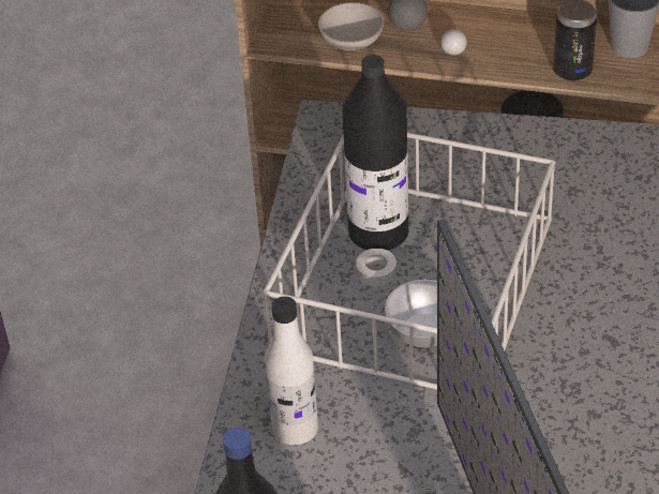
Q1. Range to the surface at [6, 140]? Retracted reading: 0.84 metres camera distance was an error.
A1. 3.67 metres

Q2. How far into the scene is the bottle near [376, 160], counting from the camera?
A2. 2.28 metres

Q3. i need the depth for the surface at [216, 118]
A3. 3.69 metres

